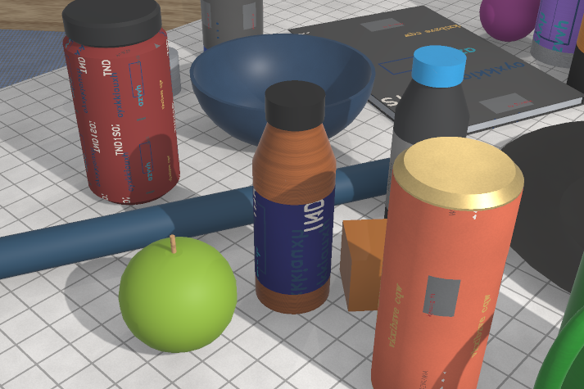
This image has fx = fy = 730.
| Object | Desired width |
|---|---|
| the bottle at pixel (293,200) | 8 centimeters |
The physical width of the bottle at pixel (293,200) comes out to 4.3 centimeters.
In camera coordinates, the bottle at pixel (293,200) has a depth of 37.4 centimeters.
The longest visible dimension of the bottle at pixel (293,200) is 13.3 centimeters.
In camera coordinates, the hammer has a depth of 43.9 centimeters.
